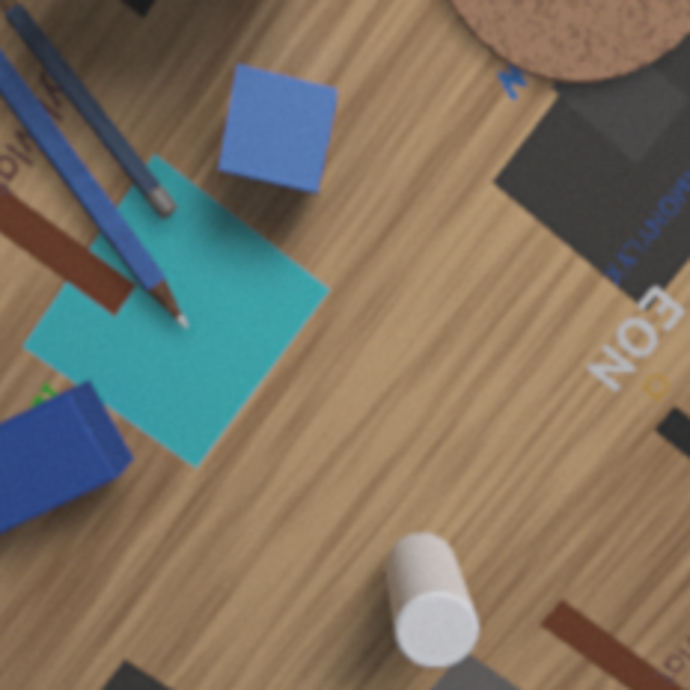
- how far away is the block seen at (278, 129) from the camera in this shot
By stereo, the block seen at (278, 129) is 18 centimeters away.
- 18 centimeters
